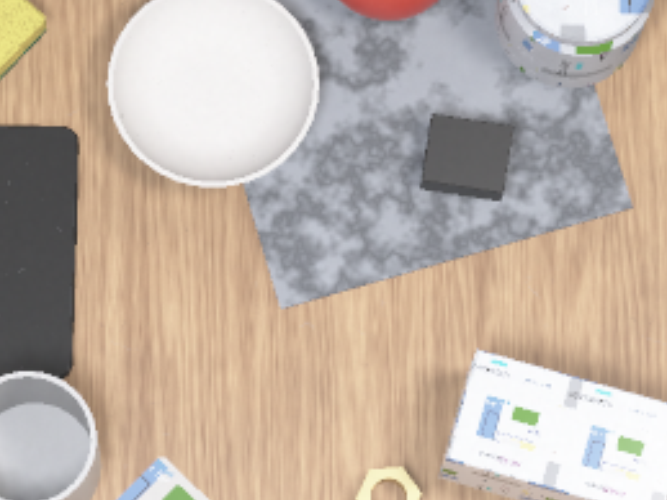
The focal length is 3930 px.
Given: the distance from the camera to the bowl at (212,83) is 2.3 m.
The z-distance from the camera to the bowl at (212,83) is 2.3 m.
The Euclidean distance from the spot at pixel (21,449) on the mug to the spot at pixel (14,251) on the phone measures 0.12 m.
